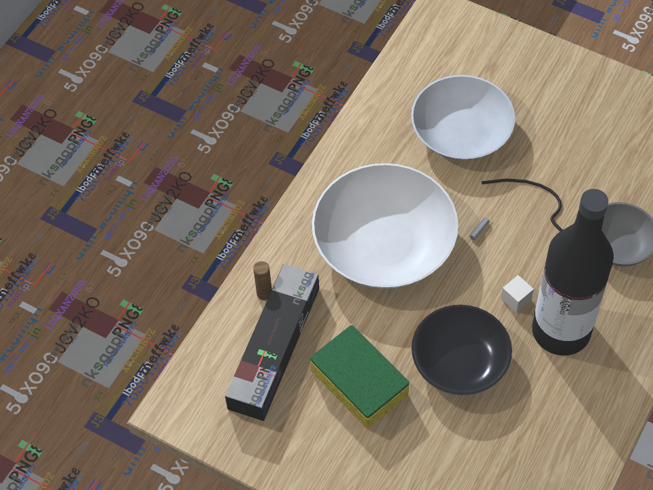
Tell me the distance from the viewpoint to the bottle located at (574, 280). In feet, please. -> The camera is 5.3 feet from the bottle located at (574, 280).
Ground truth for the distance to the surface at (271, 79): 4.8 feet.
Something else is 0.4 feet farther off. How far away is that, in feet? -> That would be 5.2 feet.
